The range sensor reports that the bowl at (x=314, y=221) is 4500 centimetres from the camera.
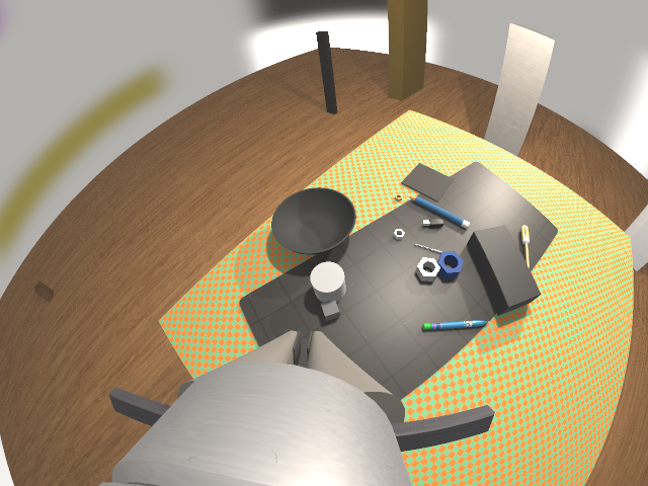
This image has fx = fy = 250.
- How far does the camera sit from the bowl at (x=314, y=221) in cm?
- That 4500 centimetres doesn't fit this picture. I'd estimate 46.1 centimetres.
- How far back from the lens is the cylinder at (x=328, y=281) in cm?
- 34.6 centimetres
